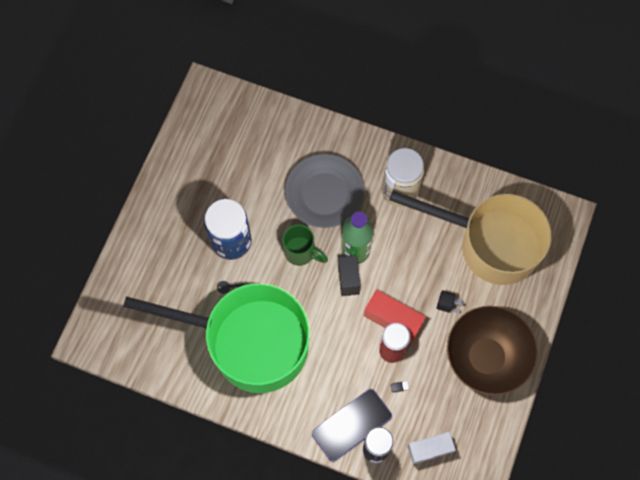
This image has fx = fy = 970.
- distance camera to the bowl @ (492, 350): 1.99m
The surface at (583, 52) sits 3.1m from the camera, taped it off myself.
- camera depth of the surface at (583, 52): 3.1m
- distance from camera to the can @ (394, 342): 1.87m
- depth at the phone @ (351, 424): 1.95m
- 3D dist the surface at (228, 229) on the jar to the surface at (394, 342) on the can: 0.4m
